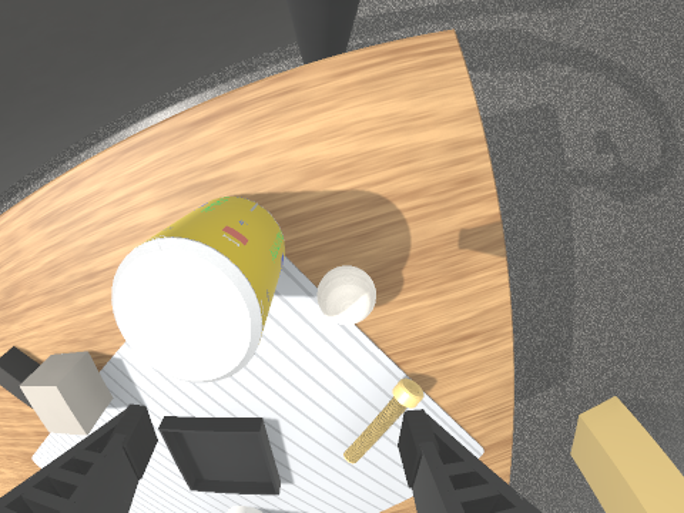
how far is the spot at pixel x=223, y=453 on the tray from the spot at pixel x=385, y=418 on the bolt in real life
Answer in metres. around 0.17 metres
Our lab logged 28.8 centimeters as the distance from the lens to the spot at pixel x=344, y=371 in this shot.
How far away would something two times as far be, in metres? 0.576 metres
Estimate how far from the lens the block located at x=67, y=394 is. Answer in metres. around 0.231 metres
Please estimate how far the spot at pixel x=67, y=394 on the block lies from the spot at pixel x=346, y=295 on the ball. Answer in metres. around 0.253 metres
